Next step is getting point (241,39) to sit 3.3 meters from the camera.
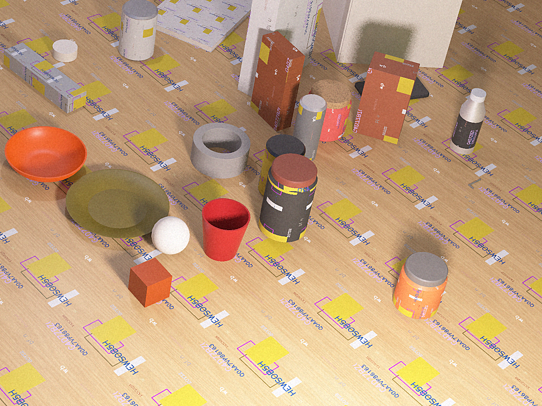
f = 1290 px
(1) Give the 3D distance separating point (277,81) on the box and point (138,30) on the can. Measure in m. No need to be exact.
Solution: 0.3 meters
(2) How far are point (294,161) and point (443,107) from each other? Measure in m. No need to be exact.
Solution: 0.6 meters
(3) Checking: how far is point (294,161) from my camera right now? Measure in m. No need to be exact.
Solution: 2.3 meters
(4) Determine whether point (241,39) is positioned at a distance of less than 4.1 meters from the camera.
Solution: Yes
